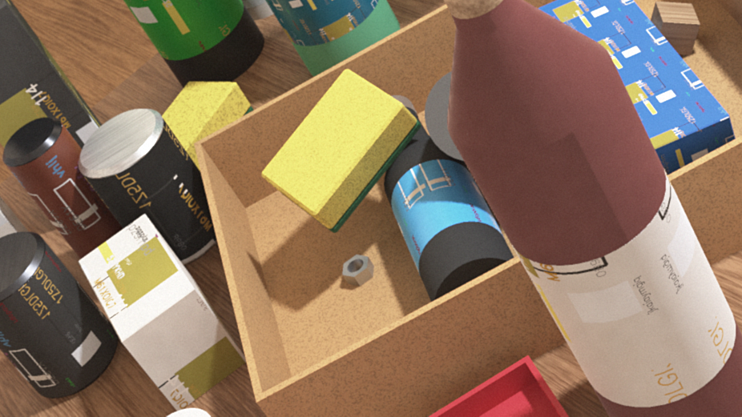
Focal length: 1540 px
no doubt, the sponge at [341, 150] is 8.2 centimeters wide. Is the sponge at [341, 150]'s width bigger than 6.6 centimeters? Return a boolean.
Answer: true
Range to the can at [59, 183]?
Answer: 141 centimeters
